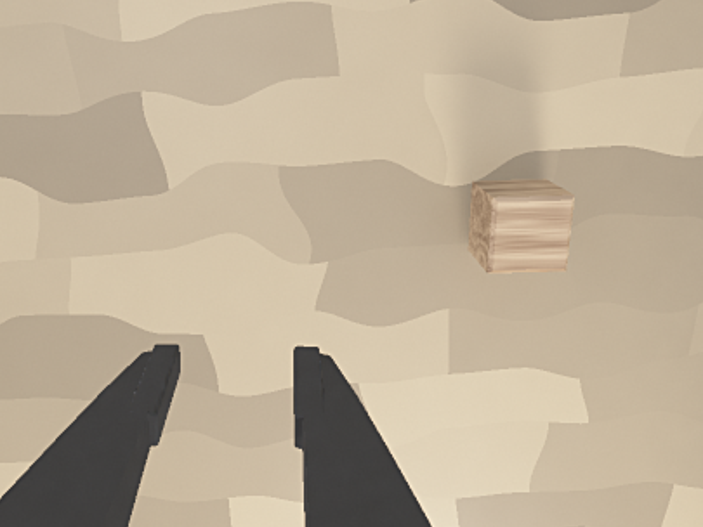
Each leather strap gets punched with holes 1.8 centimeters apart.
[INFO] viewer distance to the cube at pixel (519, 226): 19.2 centimeters
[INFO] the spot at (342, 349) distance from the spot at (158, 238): 7.7 centimeters
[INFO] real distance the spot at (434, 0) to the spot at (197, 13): 7.4 centimeters
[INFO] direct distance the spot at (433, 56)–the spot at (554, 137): 4.9 centimeters
